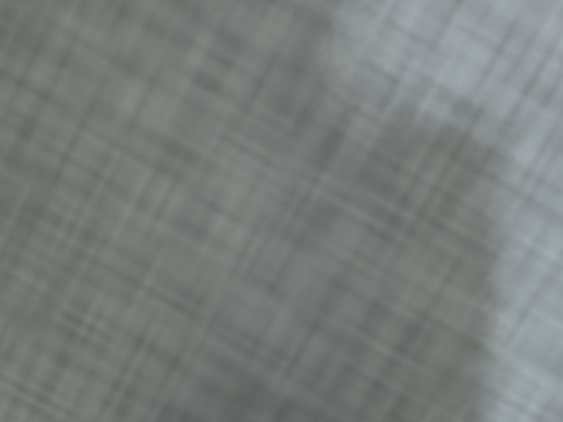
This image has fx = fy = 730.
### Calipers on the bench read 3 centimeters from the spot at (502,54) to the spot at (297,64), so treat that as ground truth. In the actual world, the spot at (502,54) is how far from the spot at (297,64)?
3 centimeters

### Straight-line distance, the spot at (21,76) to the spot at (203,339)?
5 centimeters

